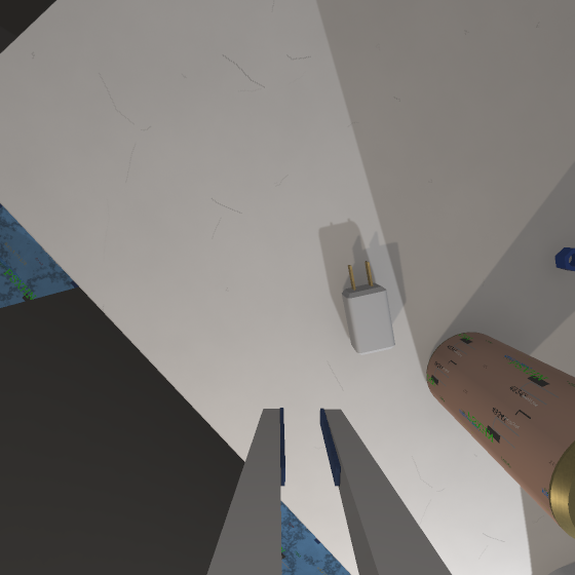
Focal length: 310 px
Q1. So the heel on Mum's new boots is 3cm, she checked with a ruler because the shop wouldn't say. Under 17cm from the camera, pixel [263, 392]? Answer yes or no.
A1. No

